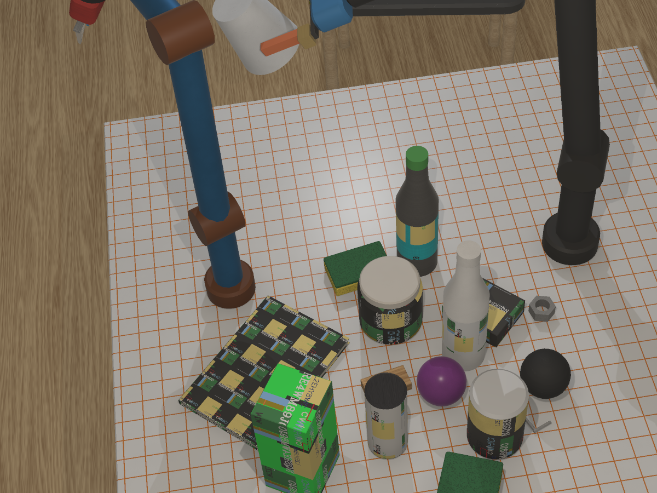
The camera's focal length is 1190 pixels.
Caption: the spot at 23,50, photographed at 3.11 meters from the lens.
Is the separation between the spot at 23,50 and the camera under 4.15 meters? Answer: Yes.
